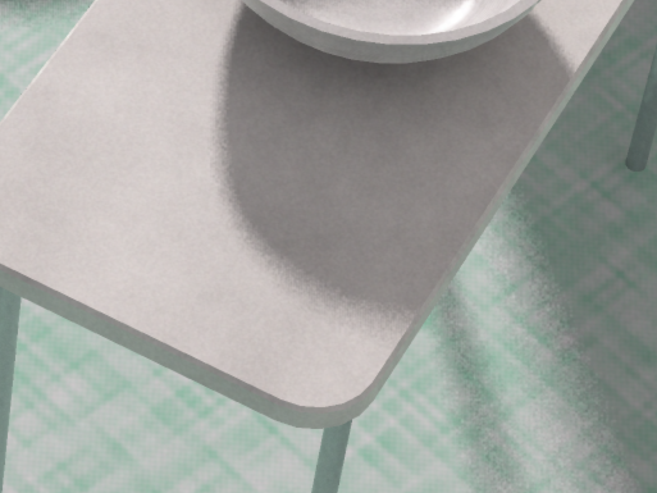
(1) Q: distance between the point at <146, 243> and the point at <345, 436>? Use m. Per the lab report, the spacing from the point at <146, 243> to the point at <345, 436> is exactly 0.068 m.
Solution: 0.068
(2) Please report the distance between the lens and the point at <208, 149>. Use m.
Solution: 0.981
